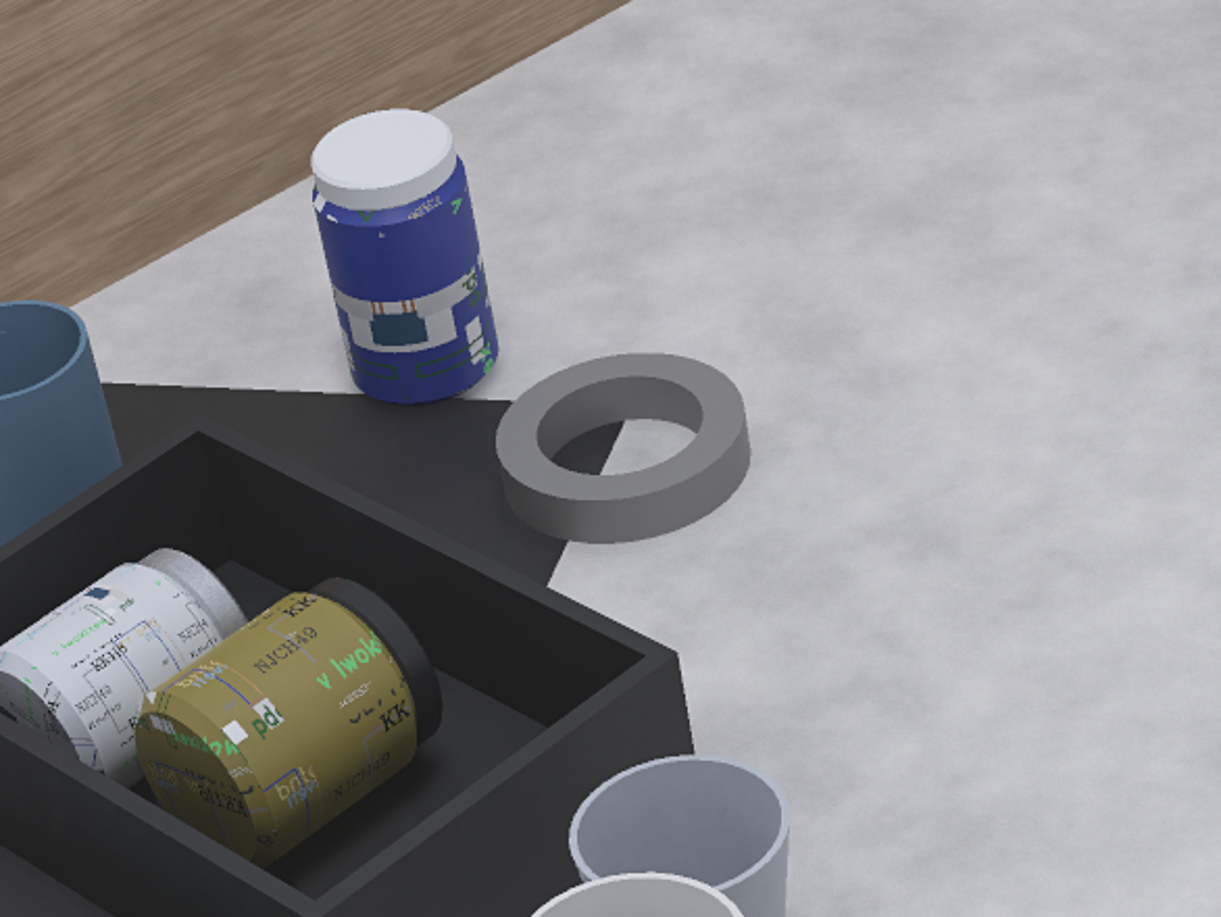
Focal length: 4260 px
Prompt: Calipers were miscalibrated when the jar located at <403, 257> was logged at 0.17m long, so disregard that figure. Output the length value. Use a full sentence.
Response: The overall length of the jar located at <403, 257> works out to 0.14m.

